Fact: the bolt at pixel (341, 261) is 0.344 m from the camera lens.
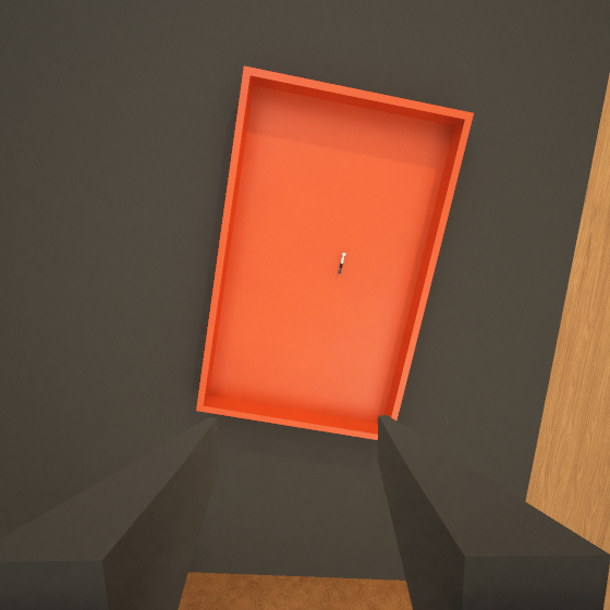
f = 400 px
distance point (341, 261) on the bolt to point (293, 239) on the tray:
0.046 m
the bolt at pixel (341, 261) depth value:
0.344 m
